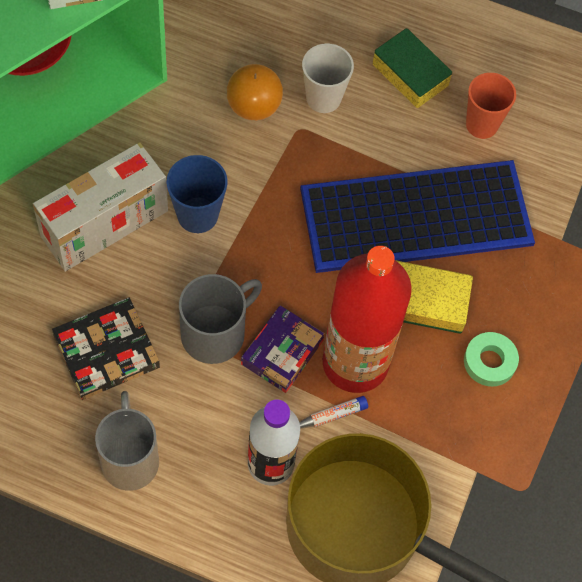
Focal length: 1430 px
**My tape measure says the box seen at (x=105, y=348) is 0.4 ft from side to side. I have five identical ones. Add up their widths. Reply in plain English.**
It works out to 2 ft.

